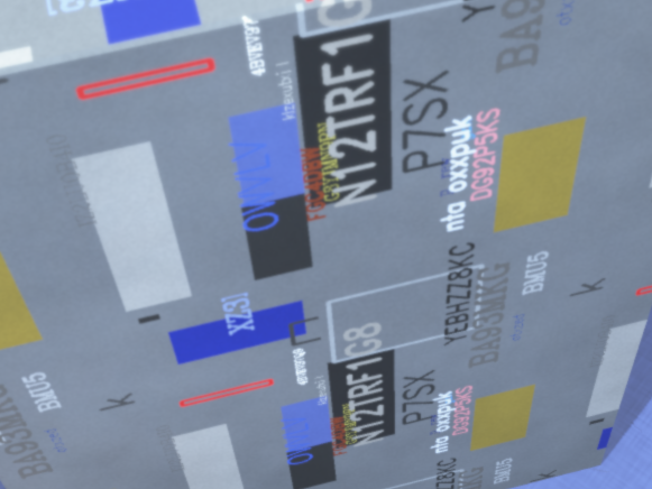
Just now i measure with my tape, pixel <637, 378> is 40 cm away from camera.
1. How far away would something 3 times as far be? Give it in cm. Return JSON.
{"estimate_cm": 120}
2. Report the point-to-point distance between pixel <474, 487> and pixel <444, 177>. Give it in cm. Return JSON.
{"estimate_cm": 15.9}
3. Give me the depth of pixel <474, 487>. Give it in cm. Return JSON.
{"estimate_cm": 37.3}
